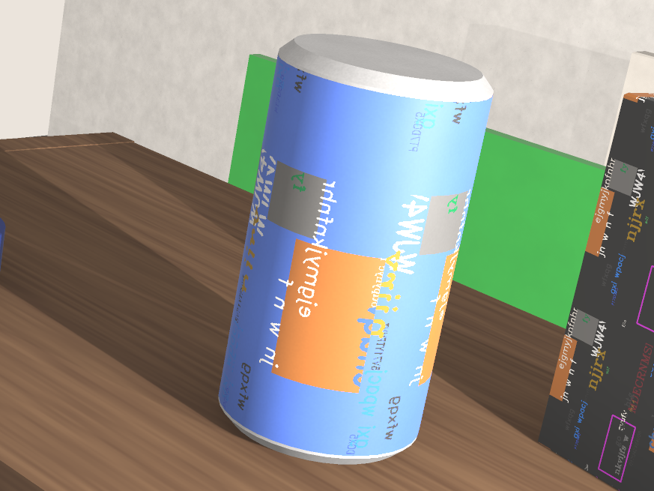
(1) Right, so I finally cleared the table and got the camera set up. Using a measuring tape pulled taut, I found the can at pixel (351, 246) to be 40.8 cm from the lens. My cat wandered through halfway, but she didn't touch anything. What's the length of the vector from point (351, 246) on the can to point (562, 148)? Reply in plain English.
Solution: Measured in 3D, the distance from point (351, 246) on the can to point (562, 148) is 357.1 cm.
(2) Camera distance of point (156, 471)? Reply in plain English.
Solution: The distance between the lens and point (156, 471) is 40.8 cm.
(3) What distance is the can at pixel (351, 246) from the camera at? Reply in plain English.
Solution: The depth of the can at pixel (351, 246) is 40.8 cm.
